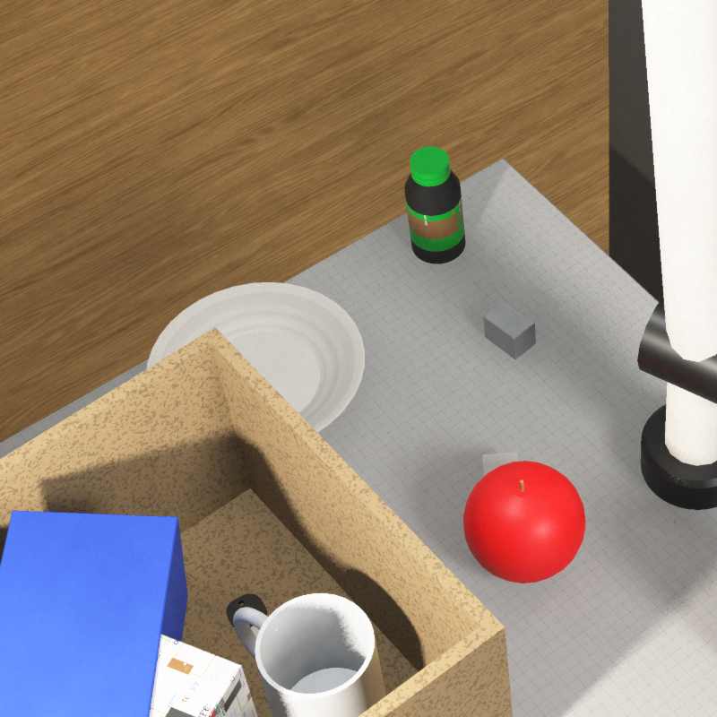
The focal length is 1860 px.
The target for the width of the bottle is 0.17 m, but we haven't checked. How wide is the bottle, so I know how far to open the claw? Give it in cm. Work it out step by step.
Depth ≈ 143.6 cm
Endpoints: (407, 208), (461, 202)
Size in the image = √((461 − 407)² + (208 − 202)²) = 54 px
True size = depth × size in the image ÷ focal length = 143.6 × 54 ÷ 1860 = 4.2 cm
